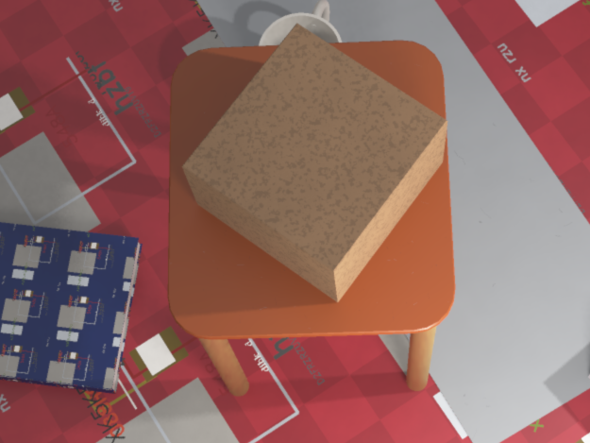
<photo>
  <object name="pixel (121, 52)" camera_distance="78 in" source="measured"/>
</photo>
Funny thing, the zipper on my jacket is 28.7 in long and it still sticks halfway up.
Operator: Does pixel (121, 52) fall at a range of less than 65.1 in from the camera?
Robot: No
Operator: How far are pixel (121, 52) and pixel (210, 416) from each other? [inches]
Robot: Pixel (121, 52) and pixel (210, 416) are 22.1 in apart.
